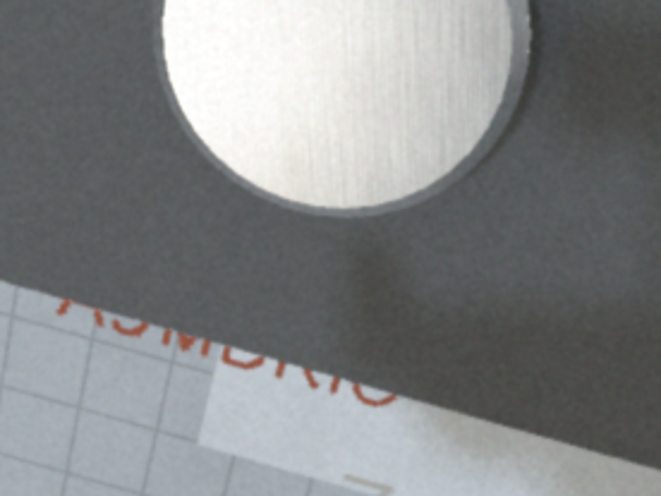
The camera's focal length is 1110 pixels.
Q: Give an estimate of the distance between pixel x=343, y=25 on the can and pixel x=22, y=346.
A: roughly 148 millimetres
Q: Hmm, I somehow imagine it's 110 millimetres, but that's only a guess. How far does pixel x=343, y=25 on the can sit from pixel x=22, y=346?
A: roughly 148 millimetres
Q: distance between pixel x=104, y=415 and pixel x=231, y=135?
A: roughly 117 millimetres
